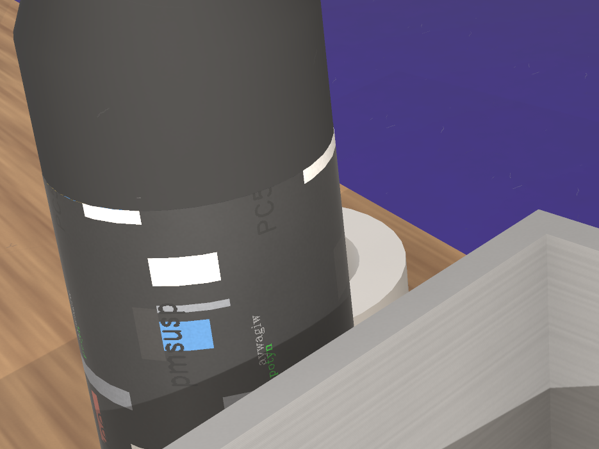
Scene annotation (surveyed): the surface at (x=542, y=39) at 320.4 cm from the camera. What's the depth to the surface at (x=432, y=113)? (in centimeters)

288.2 cm

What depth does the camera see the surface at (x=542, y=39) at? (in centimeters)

320.4 cm

